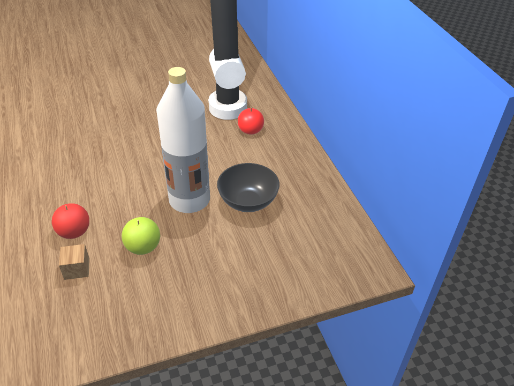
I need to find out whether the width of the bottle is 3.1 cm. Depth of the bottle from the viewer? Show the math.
Actual size ≈ 8.4 cm
Edge pixels: (161, 142), (206, 137)
Apparent size = √((206 - 161)² + (142 - 137)²) = 45 px
Focal length ≈ 550 px
Distance = focal length × actual size / apparent size = 550 × 8.4 / 45 = 102.7 cm
